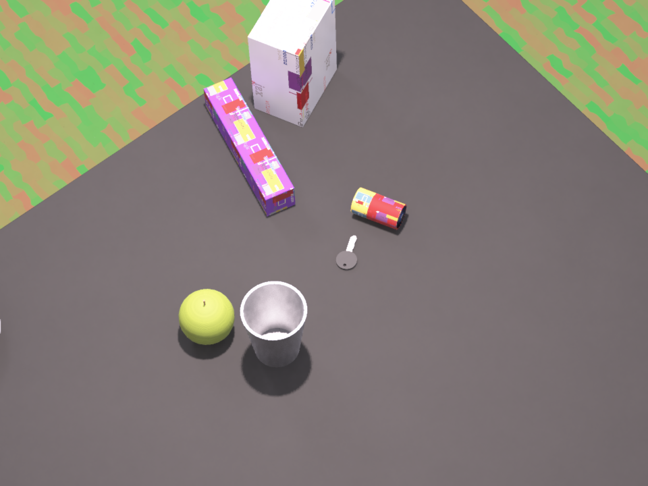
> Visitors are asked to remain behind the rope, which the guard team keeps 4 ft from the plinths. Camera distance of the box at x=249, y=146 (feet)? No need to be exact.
8 ft
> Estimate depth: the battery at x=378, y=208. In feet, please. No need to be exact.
8 ft
